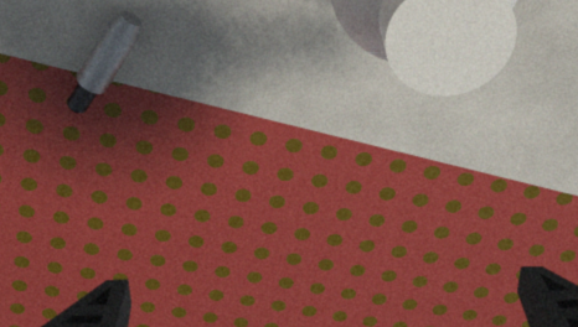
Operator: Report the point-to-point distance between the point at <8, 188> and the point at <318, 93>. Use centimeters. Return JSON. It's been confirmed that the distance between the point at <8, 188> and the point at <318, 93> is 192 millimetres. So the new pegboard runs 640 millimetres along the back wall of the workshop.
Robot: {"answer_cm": 19.2}
